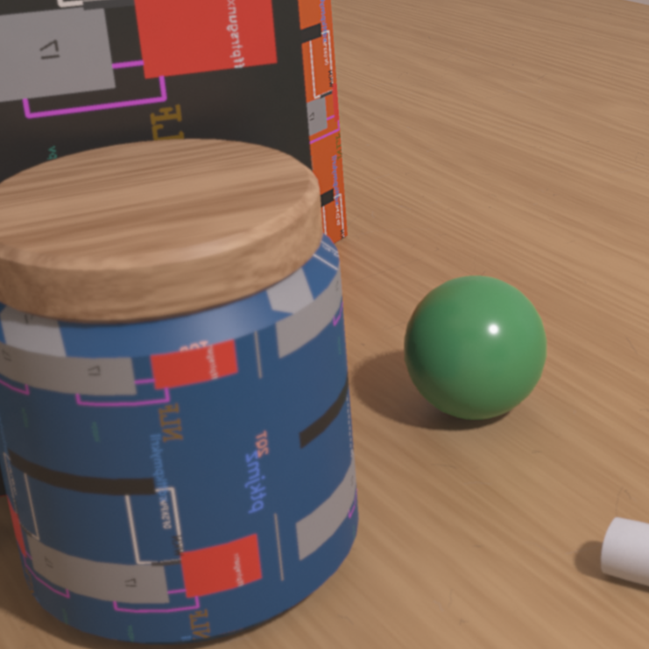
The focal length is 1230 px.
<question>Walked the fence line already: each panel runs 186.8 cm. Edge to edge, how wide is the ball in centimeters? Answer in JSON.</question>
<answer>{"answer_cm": 4.2}</answer>
